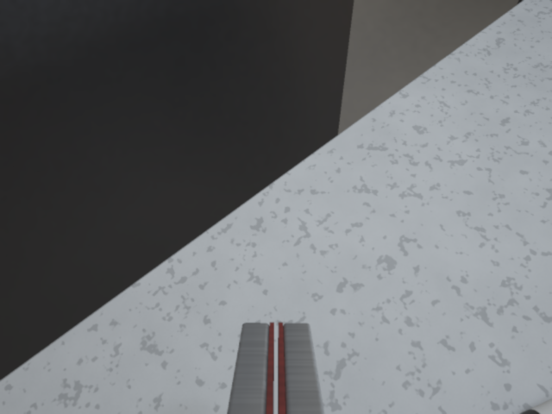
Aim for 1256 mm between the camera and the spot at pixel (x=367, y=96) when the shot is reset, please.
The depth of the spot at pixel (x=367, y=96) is 1495 mm.
